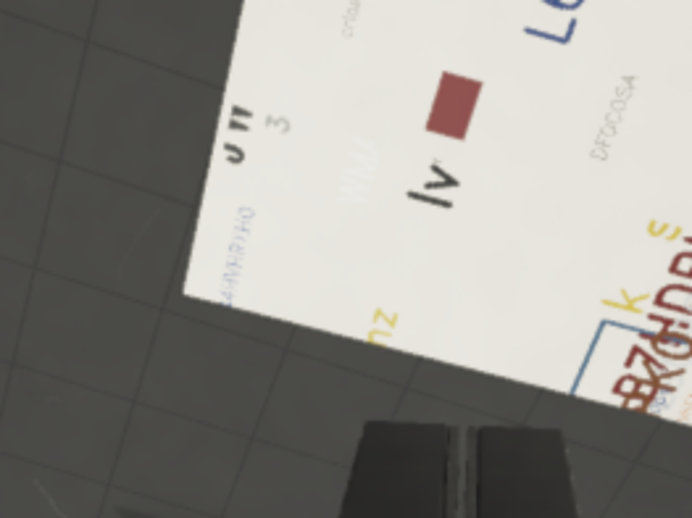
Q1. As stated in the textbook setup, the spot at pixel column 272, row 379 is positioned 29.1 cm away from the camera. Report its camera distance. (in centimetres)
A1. 29.1

